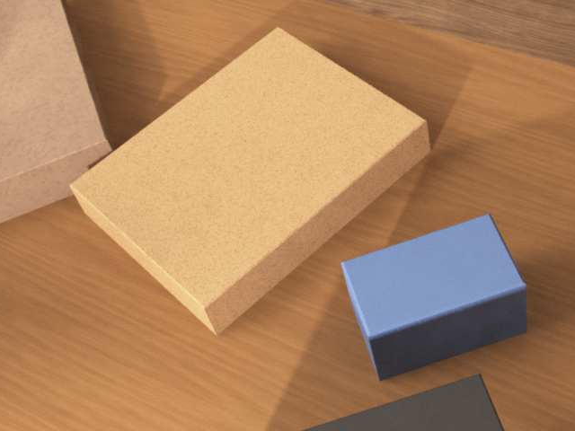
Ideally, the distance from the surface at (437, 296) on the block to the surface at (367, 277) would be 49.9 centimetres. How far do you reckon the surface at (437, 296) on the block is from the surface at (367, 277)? 3.7 centimetres
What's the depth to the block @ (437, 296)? 51.1 centimetres
